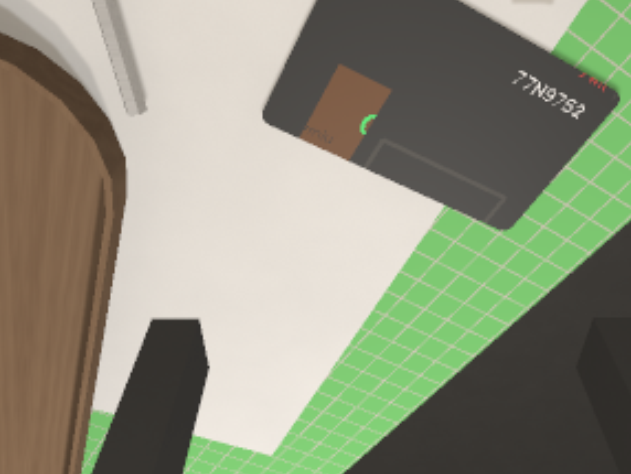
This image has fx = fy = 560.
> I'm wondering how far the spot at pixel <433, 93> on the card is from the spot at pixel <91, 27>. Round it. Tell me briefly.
About 9 cm apart.
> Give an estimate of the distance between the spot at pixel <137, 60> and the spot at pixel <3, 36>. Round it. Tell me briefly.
~3 cm
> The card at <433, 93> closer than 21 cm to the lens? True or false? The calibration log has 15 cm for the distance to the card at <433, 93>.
true
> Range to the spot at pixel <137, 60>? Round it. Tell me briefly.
15 cm.
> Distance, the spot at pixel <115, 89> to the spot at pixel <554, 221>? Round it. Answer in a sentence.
I get 14 cm.
